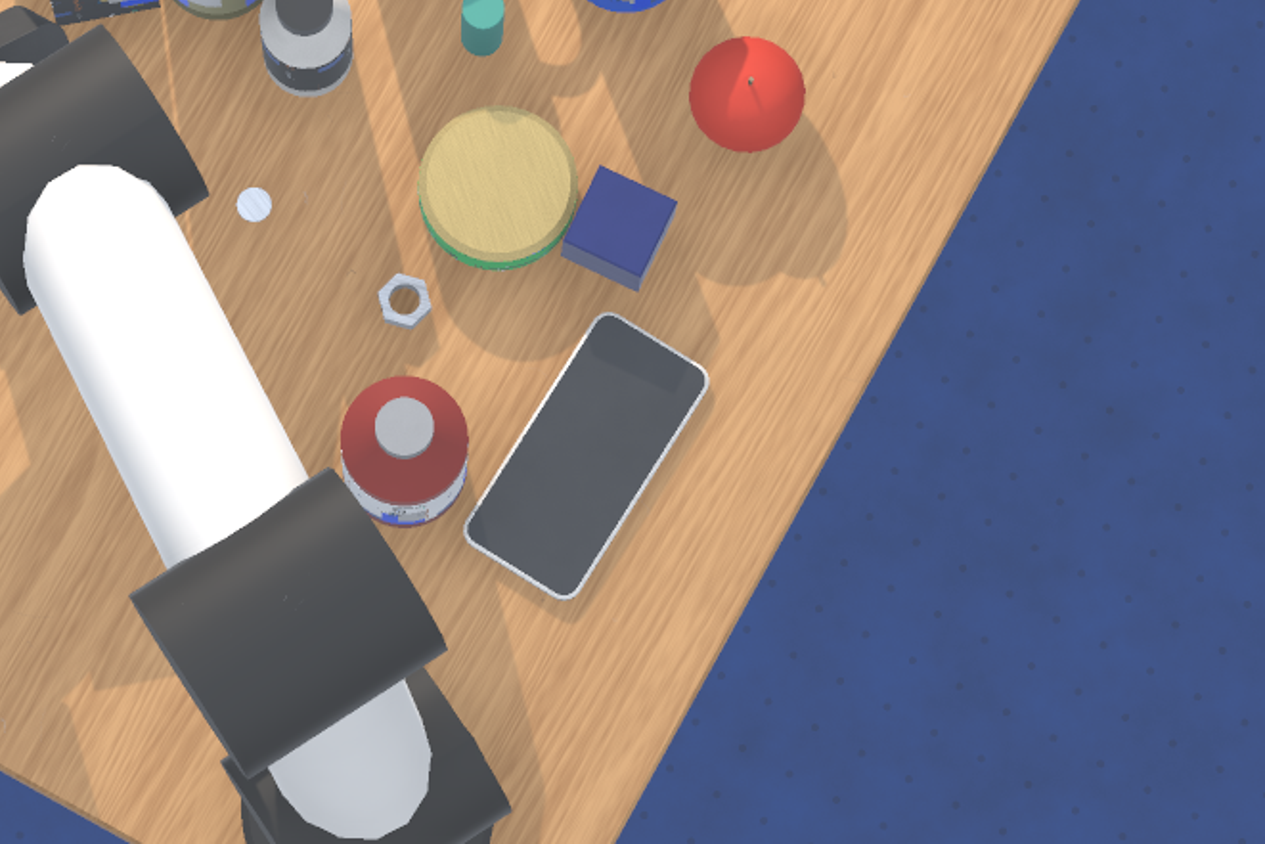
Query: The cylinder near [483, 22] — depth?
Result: 302 cm.
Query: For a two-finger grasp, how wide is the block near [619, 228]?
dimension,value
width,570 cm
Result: About 5 cm, going by the photo. Is 570 cm a typo?
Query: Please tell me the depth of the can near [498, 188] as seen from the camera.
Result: 304 cm.
